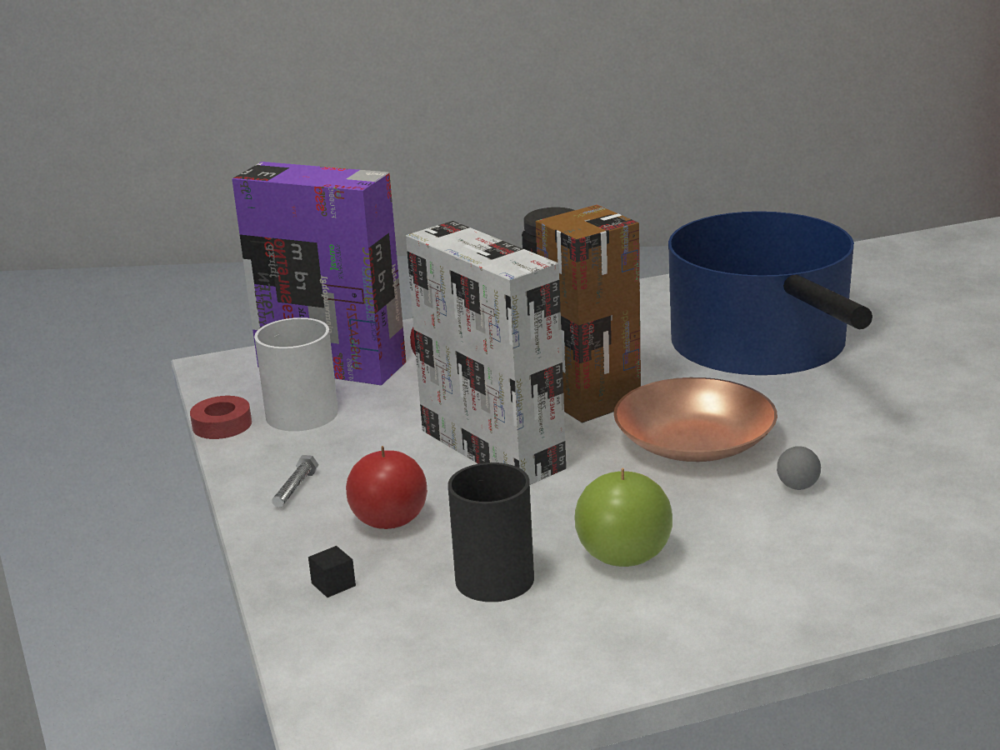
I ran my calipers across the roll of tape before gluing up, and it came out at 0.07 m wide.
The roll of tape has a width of 0.07 m.
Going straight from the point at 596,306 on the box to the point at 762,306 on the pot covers 0.23 m.
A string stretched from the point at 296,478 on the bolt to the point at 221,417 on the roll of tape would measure 0.18 m.
